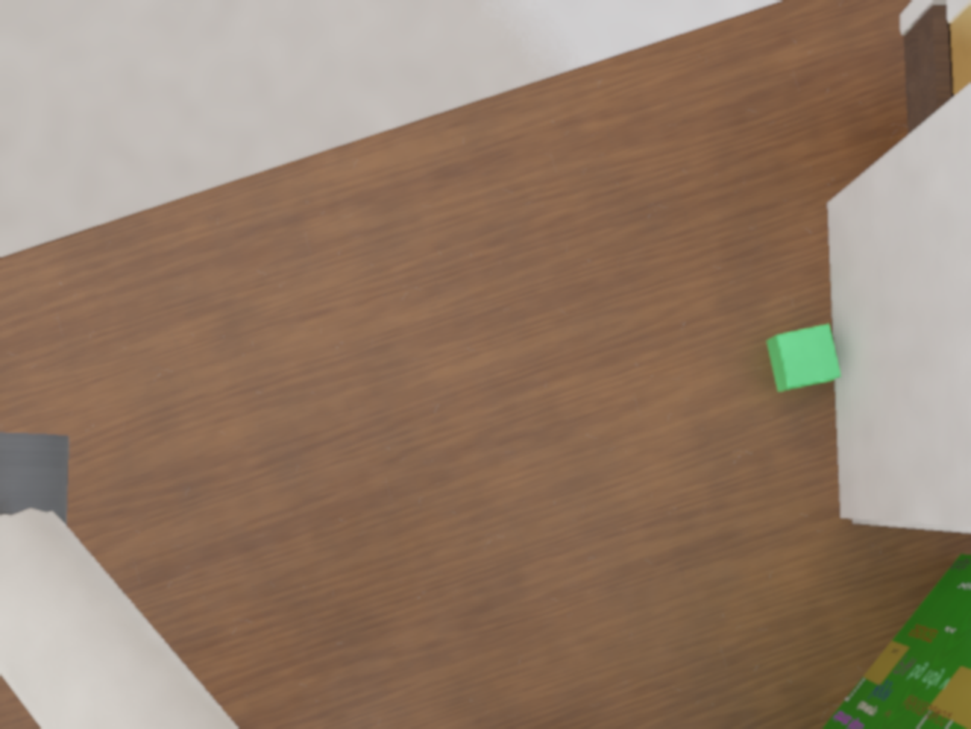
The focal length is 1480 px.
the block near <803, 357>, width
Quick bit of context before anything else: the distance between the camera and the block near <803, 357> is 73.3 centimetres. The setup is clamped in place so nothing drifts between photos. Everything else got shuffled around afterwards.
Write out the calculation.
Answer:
Depth ≈ 73.3 cm, as given
Opposite edges: (773, 364), (834, 351)
Span in pixels = √((834 − 773)² + (364 − 351)²) = 62 px
True span = depth × span in pixels / focal length = 73.3 × 62 / 1480 = 3.1 cm
